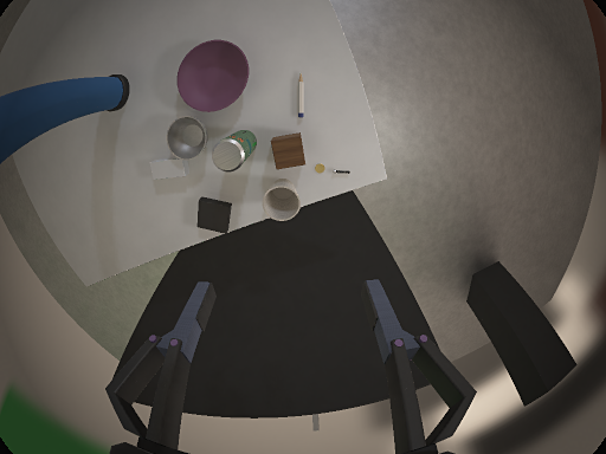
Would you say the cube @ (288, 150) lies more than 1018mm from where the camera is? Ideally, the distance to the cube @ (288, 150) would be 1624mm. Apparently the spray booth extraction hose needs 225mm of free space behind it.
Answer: nope
